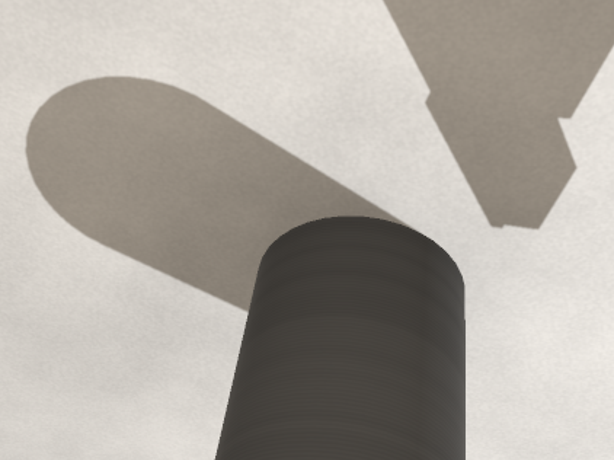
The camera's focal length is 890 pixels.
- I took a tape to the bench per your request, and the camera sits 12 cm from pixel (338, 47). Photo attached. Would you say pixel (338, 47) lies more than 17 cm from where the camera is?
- nope
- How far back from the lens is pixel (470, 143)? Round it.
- 13 cm
